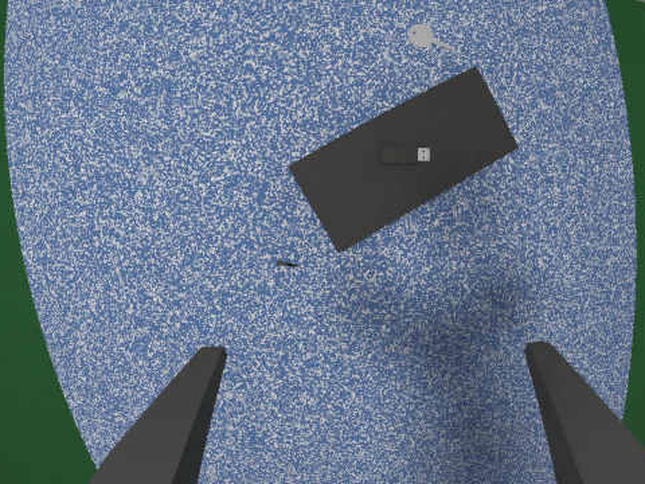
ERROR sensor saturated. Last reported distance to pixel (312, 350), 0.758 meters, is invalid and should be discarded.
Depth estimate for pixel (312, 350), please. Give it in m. 0.436 meters
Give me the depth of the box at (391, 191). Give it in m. 0.379 meters
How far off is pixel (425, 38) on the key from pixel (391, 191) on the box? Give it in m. 0.171 meters
